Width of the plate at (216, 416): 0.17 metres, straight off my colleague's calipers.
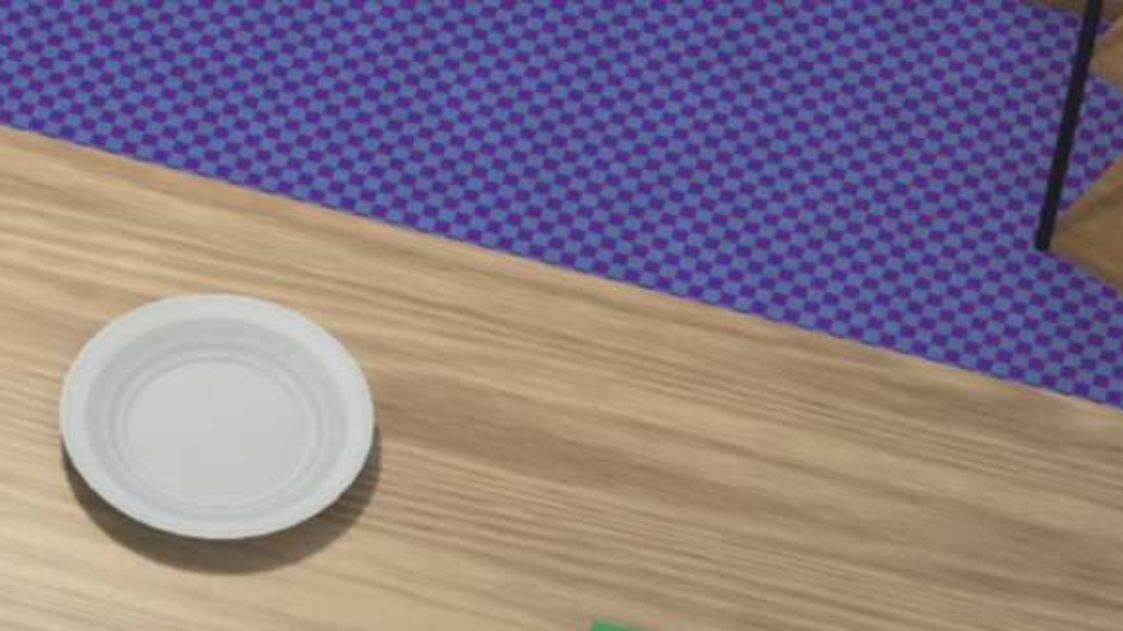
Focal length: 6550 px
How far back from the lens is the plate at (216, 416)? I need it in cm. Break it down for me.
Physical size = 17.0 cm, as given
Opposite edges: (60, 416), (372, 416)
Size in the image = 372 - 60 = 312 px
Distance = focal length * physical size / size in the image = 6550 * 17.0 / 312 = 356.9 cm
